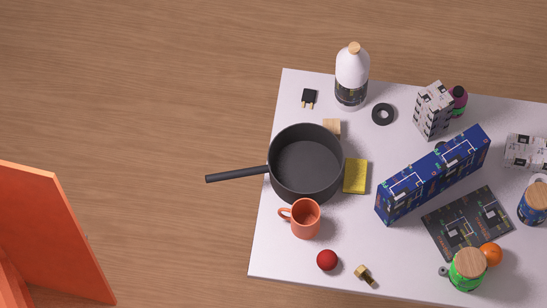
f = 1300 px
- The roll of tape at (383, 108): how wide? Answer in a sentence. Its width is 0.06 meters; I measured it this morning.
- For the roll of tape at (383, 108), the width is 0.06 meters.
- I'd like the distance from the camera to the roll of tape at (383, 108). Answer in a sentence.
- The distance between the lens and the roll of tape at (383, 108) is 3.52 meters.
